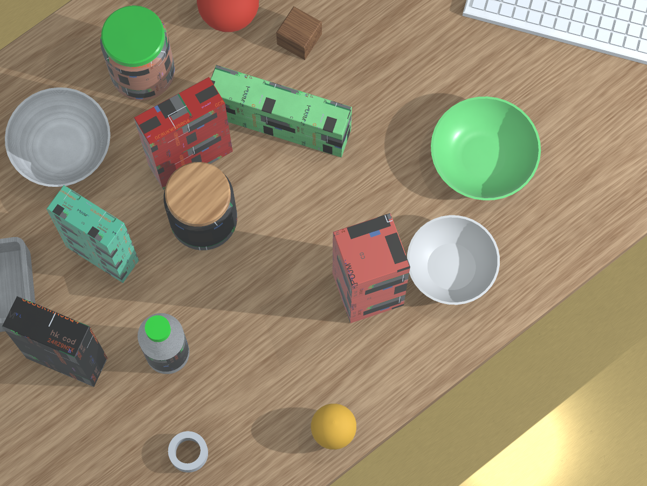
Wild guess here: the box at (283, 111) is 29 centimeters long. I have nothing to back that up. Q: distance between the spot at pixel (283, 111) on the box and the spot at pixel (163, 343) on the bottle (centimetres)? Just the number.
34
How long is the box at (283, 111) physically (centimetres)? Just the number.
18
